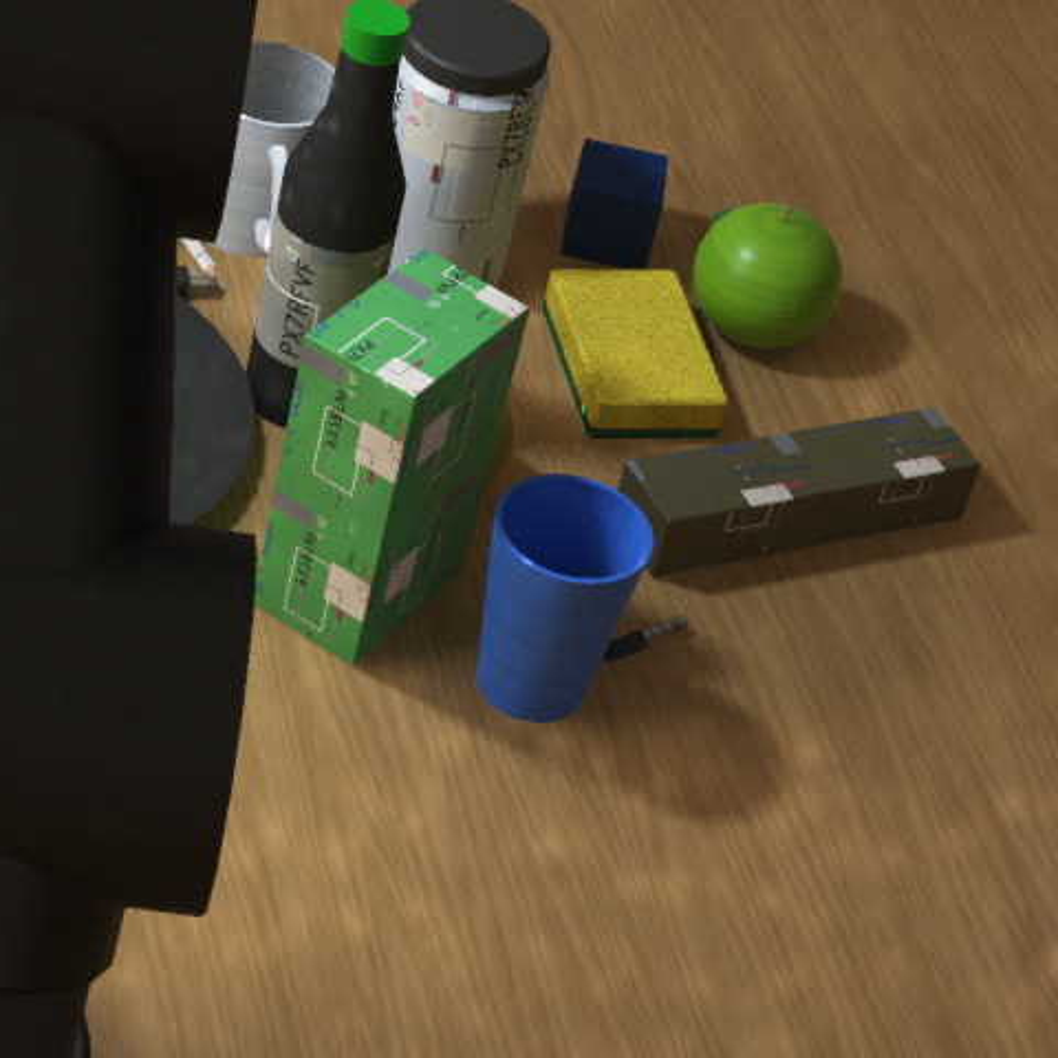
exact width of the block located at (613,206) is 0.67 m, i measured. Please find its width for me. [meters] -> 0.67 m can't be right. It looks like about 0.05 m.
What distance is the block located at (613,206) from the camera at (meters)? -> The camera is 1.84 m from the block located at (613,206).
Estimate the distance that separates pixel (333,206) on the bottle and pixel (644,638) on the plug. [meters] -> 0.25 m
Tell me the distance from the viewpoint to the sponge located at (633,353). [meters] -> Close to 1.77 m.
